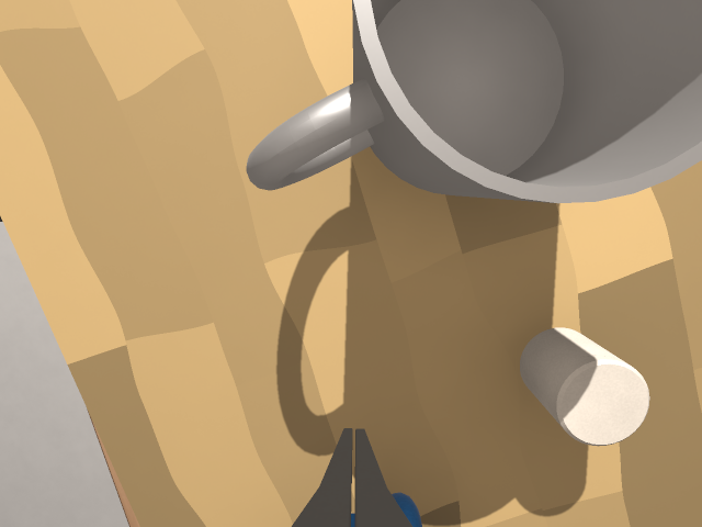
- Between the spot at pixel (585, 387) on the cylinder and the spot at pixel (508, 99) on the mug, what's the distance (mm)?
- Straight line: 106 mm.
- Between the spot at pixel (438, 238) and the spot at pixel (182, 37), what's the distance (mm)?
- I get 124 mm.
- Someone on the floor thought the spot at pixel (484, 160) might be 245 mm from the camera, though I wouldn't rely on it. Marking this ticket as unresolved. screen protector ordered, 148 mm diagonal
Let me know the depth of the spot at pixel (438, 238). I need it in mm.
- The spot at pixel (438, 238) sits about 182 mm away.
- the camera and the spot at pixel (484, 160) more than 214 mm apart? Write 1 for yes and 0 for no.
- 0
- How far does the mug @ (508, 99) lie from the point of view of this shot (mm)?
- I'd say 169 mm.
